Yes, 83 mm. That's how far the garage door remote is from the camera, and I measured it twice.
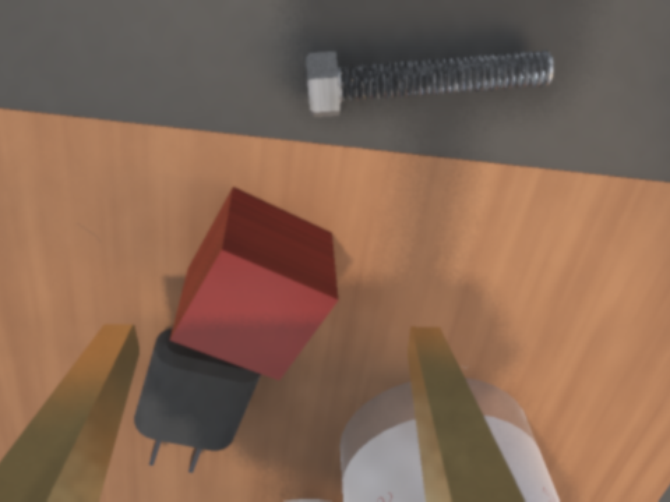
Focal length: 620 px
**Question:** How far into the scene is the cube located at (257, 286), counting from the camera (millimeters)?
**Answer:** approx. 136 mm

